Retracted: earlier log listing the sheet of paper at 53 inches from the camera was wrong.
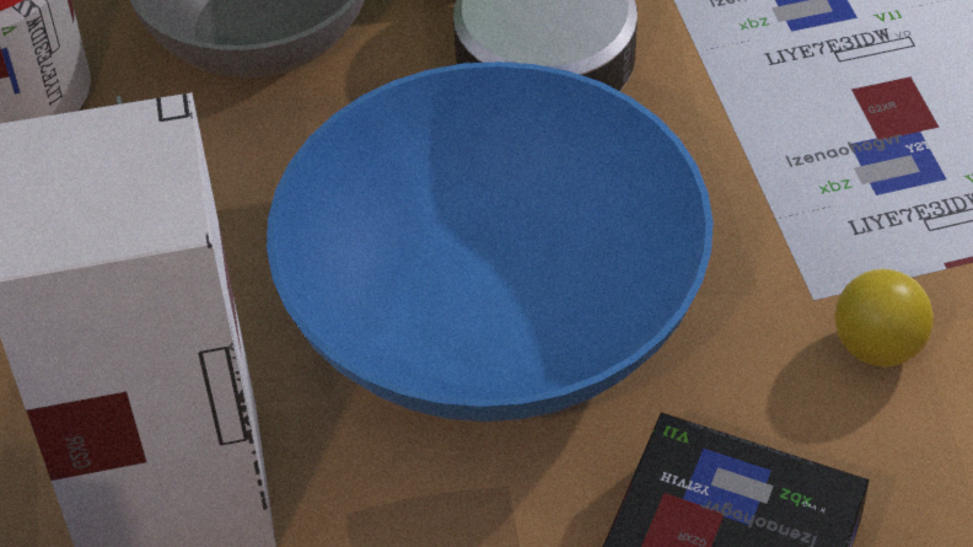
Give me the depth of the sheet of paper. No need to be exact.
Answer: About 37 inches.
